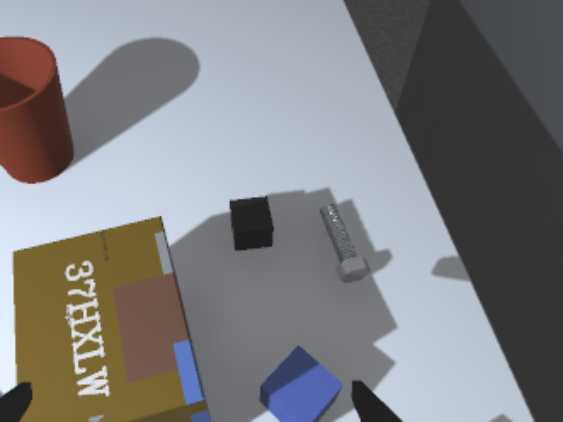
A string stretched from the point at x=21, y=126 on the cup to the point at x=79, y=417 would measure 200 millimeters.
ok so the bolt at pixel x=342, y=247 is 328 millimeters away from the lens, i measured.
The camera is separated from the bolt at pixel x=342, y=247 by 328 millimeters.
